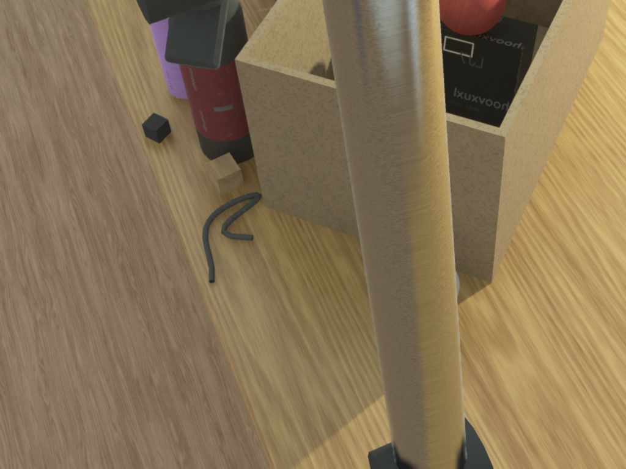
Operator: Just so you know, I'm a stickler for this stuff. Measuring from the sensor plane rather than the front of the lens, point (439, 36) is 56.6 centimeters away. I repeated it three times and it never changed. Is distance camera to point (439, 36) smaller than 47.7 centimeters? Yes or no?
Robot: No.
